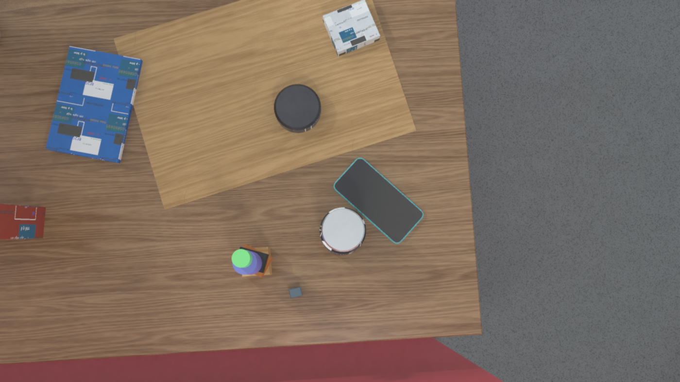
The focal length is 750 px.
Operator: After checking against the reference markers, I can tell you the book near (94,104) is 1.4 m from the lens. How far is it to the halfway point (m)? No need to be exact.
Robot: 0.7 m
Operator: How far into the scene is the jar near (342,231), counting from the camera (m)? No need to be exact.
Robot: 1.3 m
